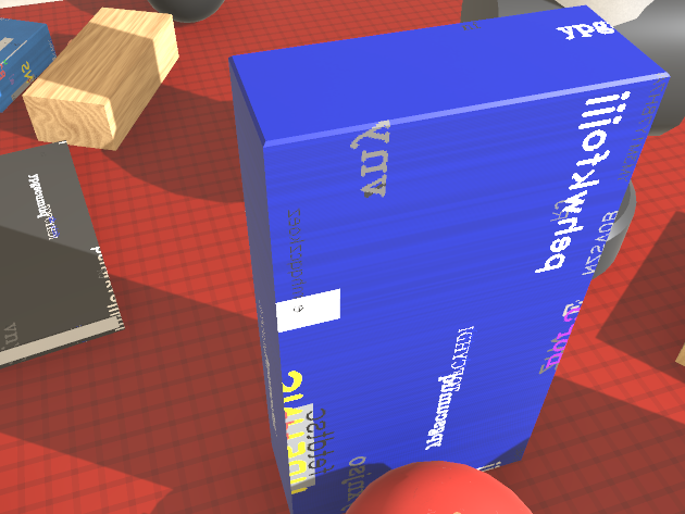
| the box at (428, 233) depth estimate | 17.2 cm |
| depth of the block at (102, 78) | 42.4 cm |
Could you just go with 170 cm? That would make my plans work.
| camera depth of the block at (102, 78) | 42.4 cm |
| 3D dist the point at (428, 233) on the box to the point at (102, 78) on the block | 31.8 cm |
